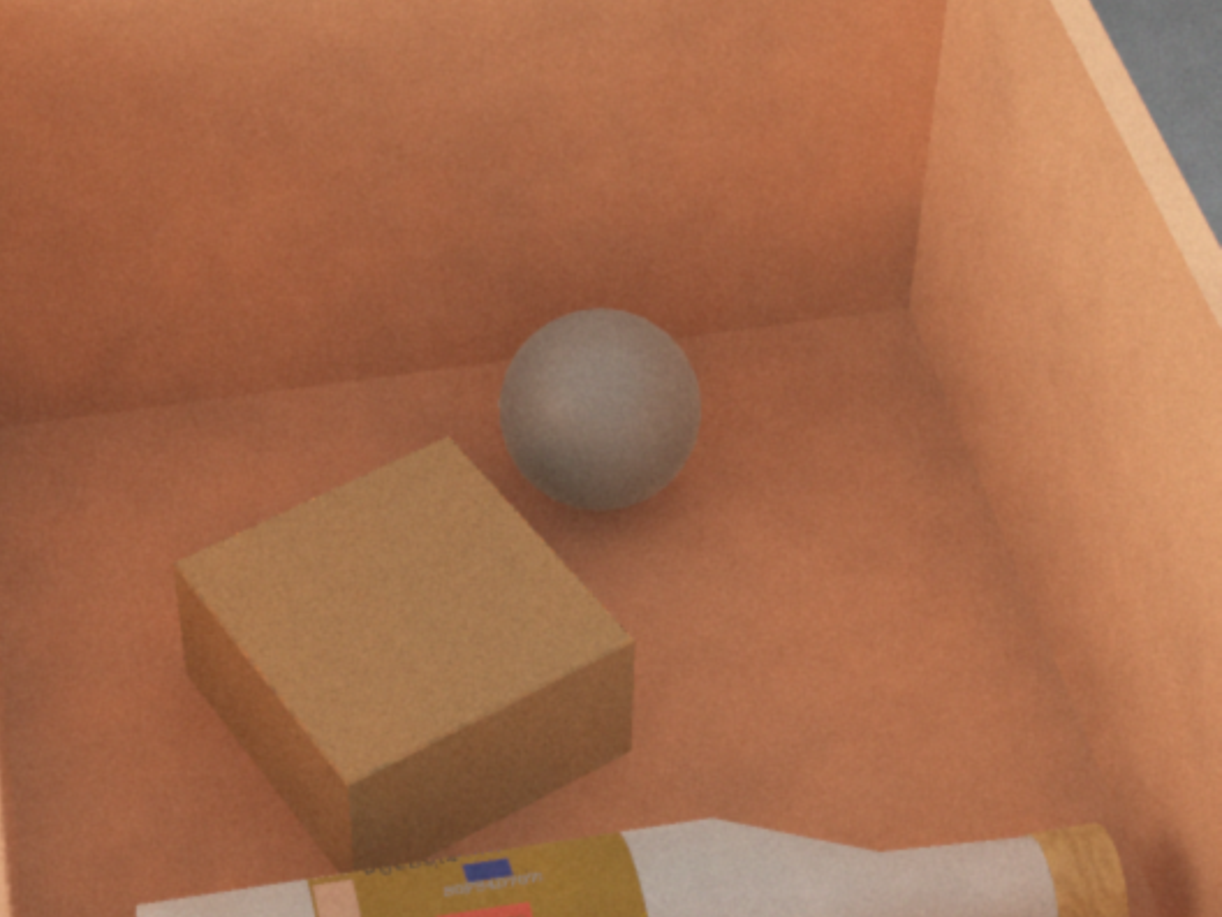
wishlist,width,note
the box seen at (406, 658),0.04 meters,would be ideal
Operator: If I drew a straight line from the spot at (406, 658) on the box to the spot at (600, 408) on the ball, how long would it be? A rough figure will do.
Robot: 0.1 meters
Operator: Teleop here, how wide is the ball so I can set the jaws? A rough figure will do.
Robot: 0.06 meters
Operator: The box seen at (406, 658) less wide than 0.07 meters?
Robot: No
